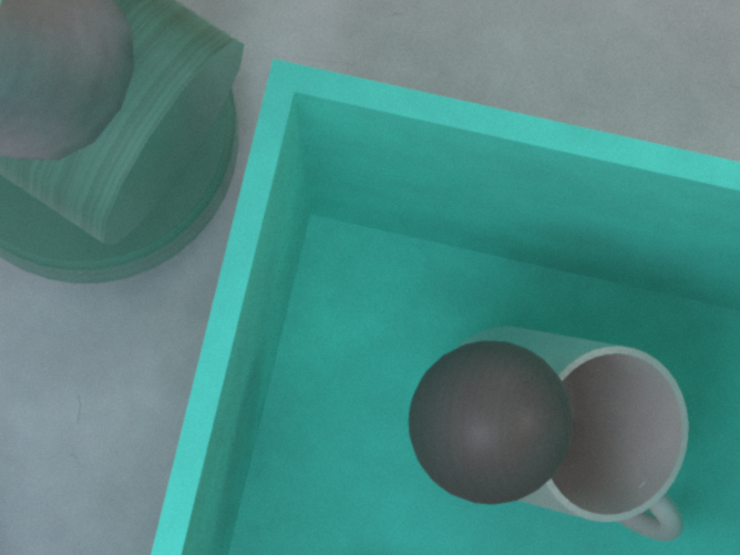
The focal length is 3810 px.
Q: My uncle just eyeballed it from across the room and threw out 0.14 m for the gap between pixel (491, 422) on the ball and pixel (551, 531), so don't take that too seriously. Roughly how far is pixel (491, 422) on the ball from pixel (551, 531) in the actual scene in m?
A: They're about 0.19 m apart.
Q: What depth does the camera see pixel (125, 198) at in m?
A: Pixel (125, 198) sits about 1.6 m away.
